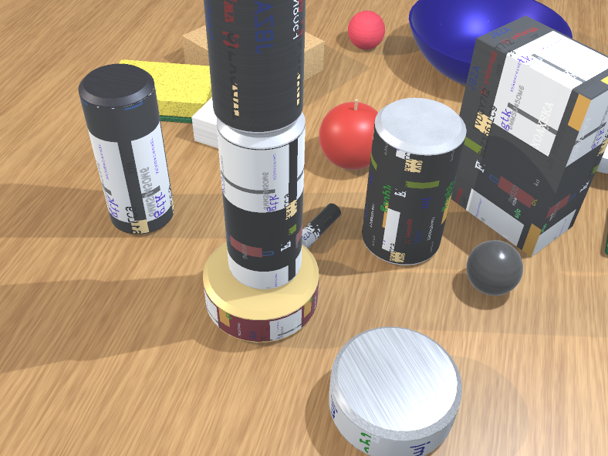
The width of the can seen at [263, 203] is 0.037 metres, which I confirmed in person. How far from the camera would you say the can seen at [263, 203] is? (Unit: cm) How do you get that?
Real size = 3.7 cm, as given
Edge pixels: (223, 205), (303, 199)
Apparent size = sqrt((303 - 223)^2 + (205 - 199)^2) = 80 px
Focal length ≈ 680 px
Depth = focal length * real size / apparent size = 680 * 3.7 / 80 = 31.4 cm
